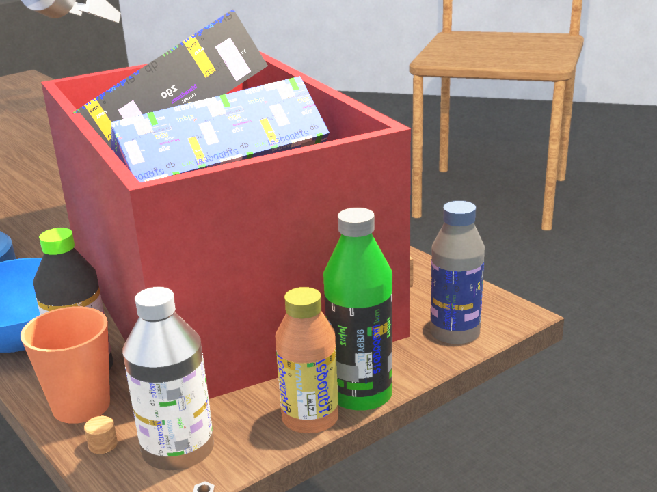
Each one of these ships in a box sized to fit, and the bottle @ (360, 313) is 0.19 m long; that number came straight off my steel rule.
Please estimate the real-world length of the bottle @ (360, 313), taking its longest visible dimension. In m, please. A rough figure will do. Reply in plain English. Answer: The span of the bottle @ (360, 313) along its longest direction is 0.19 m.
